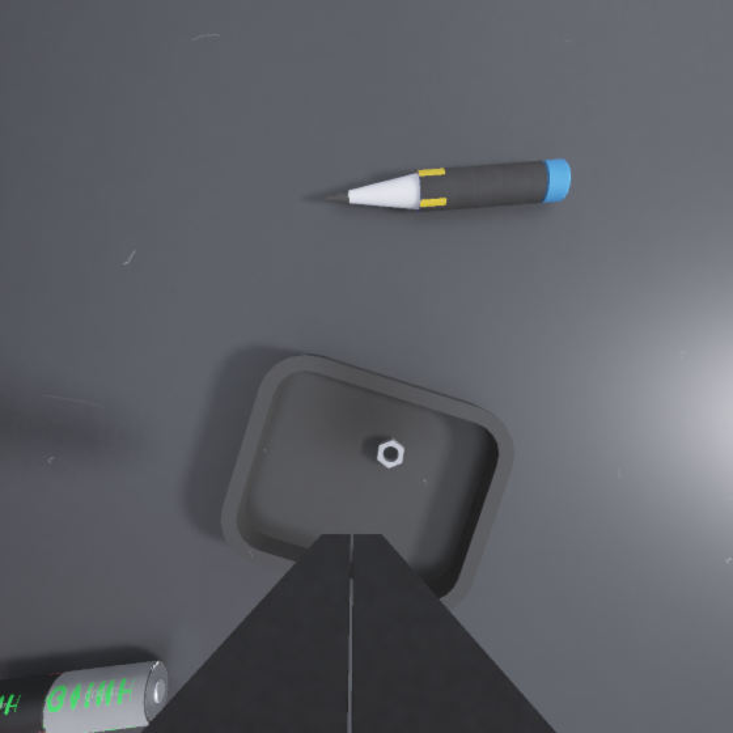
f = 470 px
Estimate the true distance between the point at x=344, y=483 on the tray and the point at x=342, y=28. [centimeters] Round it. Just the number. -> 18
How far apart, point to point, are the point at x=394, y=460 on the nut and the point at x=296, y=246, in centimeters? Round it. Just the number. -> 9
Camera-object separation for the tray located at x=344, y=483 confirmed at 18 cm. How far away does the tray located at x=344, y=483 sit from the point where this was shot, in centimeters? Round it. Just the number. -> 18
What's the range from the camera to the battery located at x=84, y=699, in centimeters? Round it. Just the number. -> 17
